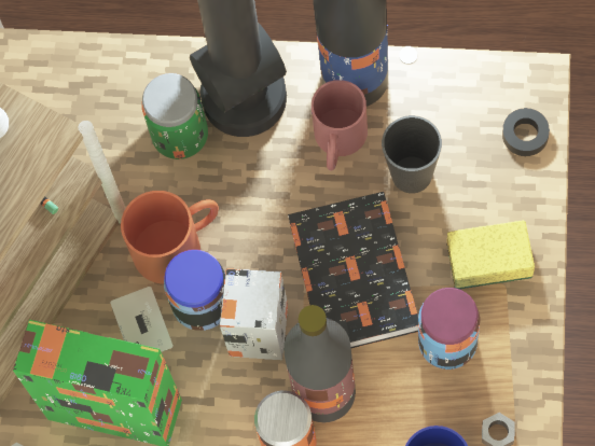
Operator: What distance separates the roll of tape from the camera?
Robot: About 243 centimeters.
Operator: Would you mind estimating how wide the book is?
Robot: About 12 centimeters.
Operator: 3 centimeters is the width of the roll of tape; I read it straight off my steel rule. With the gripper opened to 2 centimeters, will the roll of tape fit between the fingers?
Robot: No.
